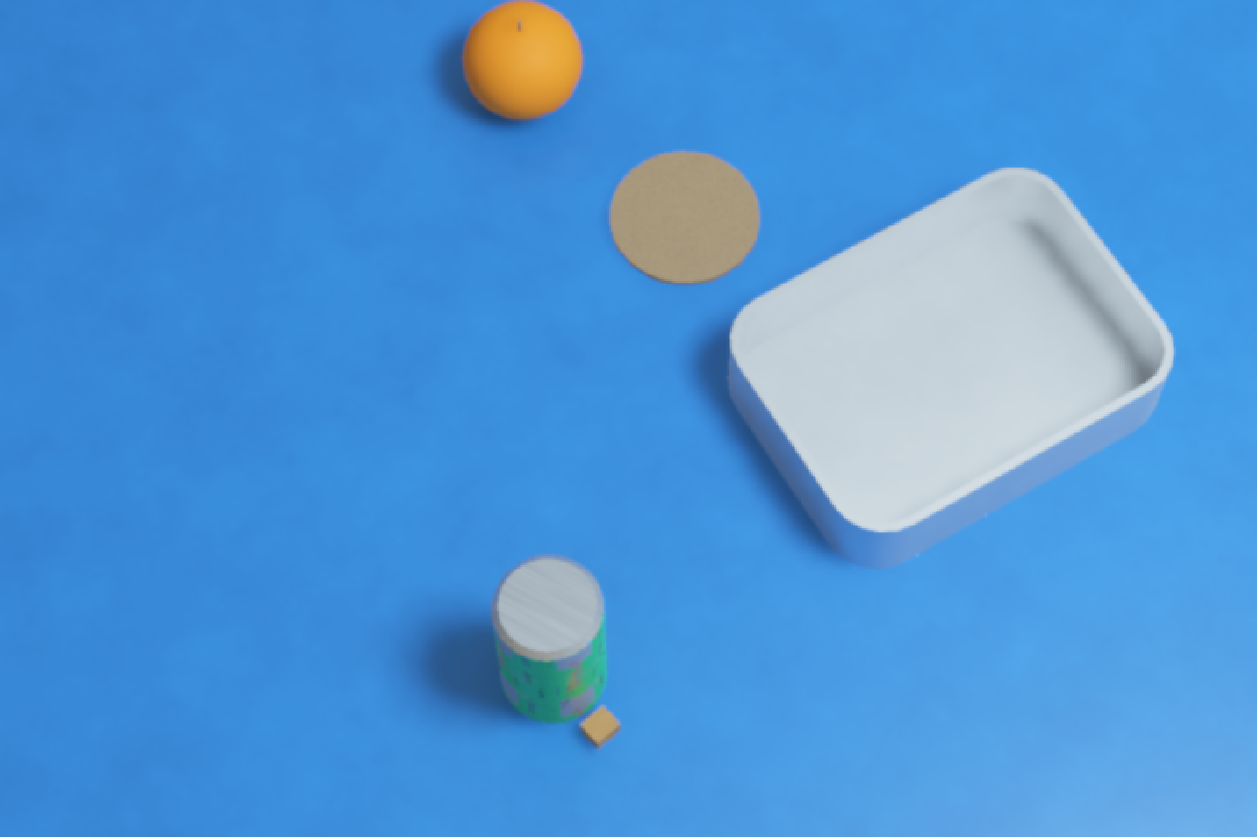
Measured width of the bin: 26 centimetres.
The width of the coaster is 10 centimetres.
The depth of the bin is 176 centimetres.
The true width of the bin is 26 centimetres.
